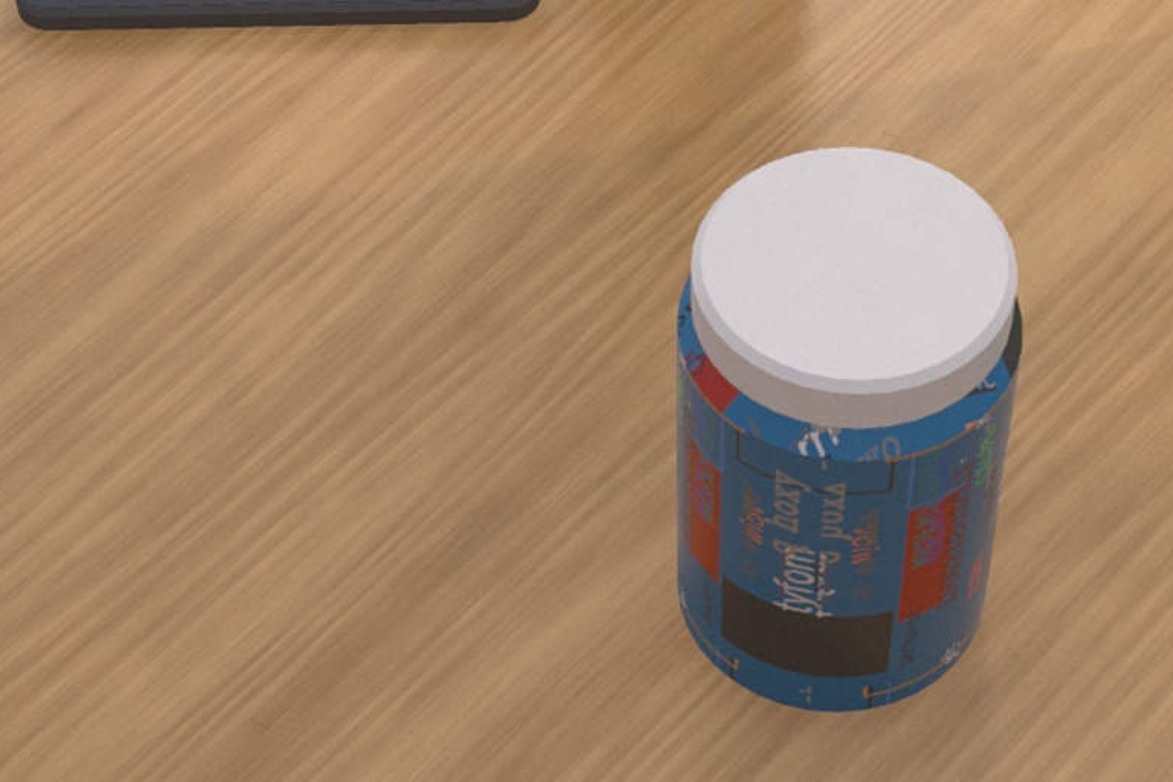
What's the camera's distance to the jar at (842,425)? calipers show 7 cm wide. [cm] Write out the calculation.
True size ≈ 7.0 cm (as stated)
Edges: (677, 429), (1008, 429)
Size in pixels = 1008 − 677 = 331 px
Focal length ≈ 2900 px
Distance from the camera = focal length × true size / size in pixels = 2900 × 7.0 / 331 = 61.3 cm
